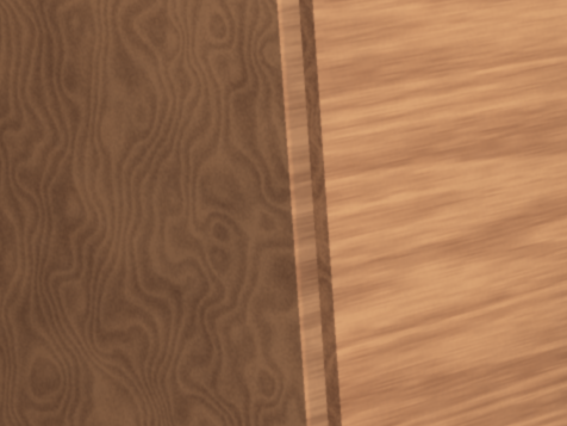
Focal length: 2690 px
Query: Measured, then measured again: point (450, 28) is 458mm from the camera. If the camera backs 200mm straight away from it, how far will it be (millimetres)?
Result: 658
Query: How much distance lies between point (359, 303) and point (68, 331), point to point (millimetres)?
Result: 70
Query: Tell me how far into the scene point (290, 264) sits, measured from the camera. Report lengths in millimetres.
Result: 444
